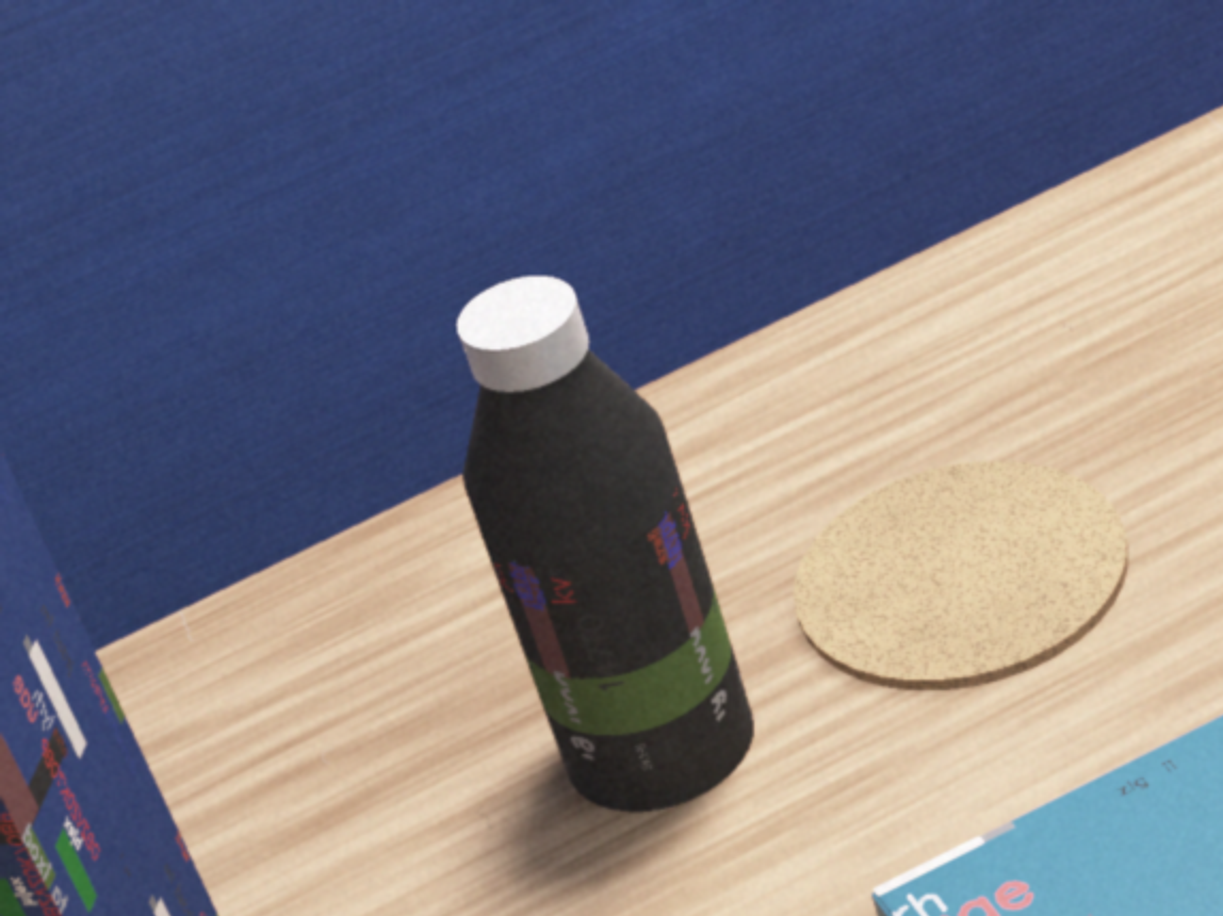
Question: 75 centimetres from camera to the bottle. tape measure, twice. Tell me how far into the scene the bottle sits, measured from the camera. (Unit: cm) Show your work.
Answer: Depth = 75.0 cm (from the question)
So the depth is 75.0 cm.
